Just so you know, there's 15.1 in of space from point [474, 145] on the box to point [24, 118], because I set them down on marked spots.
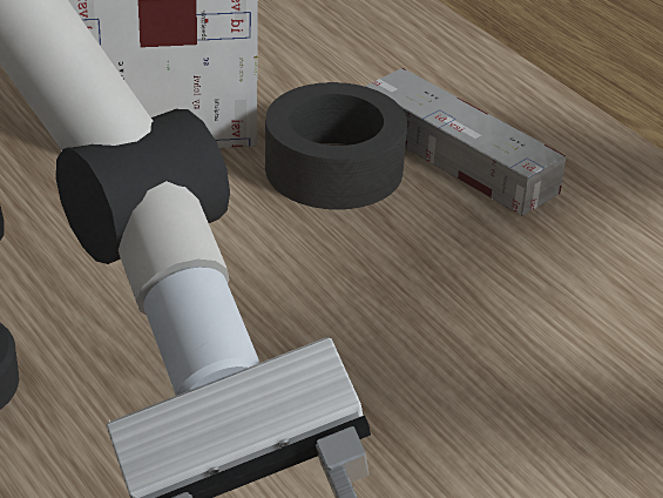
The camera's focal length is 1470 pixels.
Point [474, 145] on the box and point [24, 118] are 15.1 in apart.
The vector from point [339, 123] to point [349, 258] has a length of 6.2 in.
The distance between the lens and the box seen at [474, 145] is 45.7 in.
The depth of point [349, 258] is 43.4 in.
